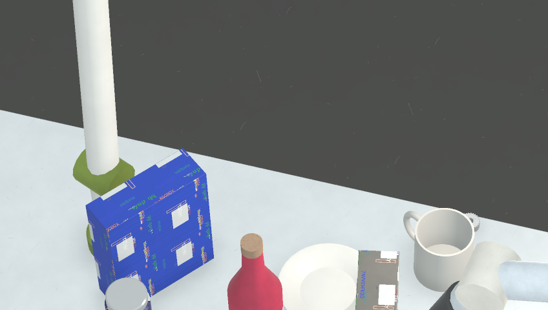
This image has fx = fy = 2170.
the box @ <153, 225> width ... 0.19 meters
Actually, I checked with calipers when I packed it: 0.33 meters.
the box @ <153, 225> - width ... 0.33 meters
